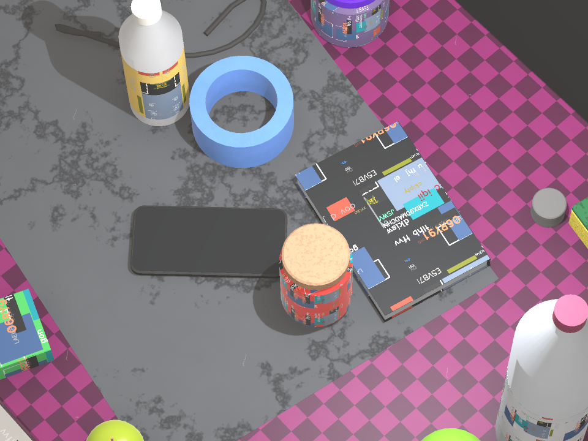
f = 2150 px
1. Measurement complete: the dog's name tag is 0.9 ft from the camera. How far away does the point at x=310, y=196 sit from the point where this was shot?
Roughly 7.4 ft.
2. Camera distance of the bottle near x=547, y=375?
Approximately 6.3 ft.
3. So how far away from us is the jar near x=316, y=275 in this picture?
It's about 6.9 ft away.
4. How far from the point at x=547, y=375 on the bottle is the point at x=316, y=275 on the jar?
Around 1 ft, point to point.
